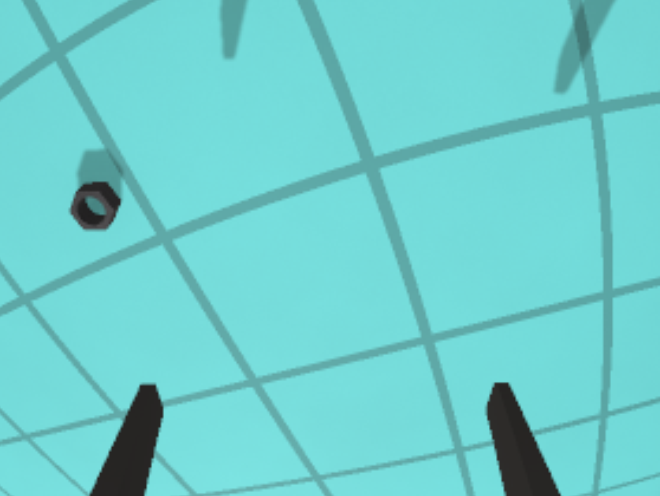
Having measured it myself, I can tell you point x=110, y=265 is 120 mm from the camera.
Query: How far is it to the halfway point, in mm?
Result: 60 mm
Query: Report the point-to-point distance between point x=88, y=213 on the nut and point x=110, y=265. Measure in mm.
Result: Approx. 16 mm
